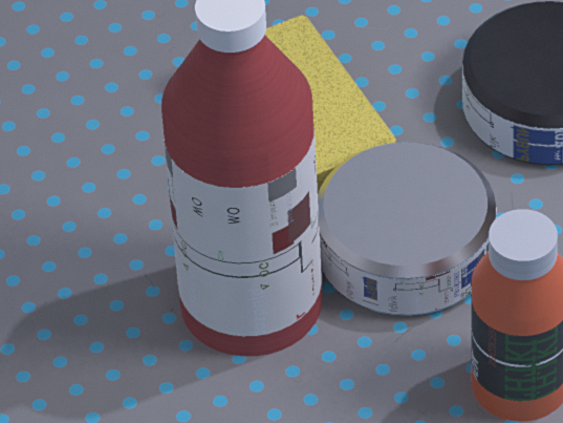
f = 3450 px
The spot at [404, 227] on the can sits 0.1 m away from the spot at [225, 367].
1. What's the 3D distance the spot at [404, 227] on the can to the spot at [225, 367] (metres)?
0.1 m
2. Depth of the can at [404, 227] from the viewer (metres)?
about 1.5 m
